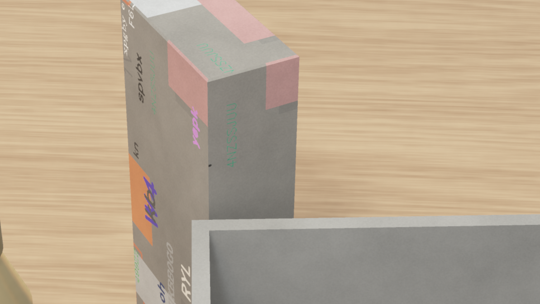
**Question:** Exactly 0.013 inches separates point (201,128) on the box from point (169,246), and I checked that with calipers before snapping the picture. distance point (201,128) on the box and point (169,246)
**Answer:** About 3.5 inches, going by the photo. Is 0.013 inches a typo?

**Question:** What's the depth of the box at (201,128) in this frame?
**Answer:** about 20.1 inches

